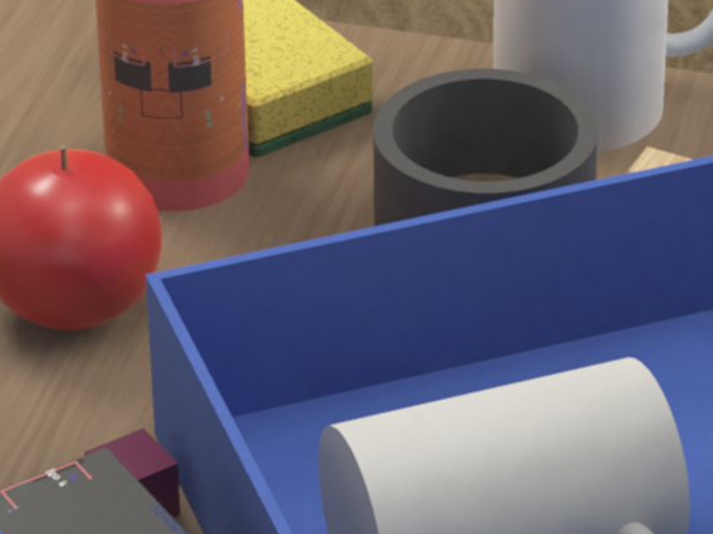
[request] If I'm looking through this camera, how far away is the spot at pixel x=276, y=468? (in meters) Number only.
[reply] 1.31
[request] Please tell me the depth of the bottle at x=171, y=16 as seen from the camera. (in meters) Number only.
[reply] 1.4
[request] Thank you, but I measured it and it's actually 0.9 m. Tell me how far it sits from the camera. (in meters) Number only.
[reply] 0.9
